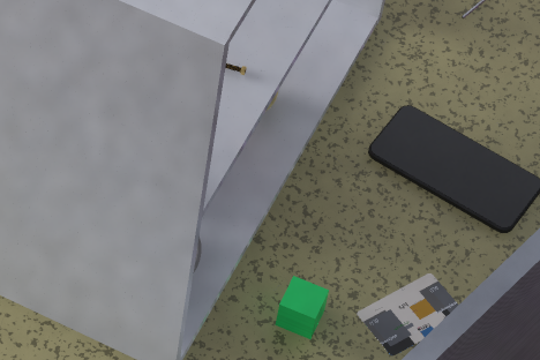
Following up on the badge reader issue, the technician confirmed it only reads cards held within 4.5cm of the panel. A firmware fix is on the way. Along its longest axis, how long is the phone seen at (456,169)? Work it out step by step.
Distance ≈ 251.8 cm
Edges: (384, 127), (526, 209)
Apparent size = √((526 − 384)² + (209 − 127)²) = 164 px
Focal length ≈ 2670 px
True size = distance × apparent size / focal length = 251.8 × 164 / 2670 = 15.5 cm
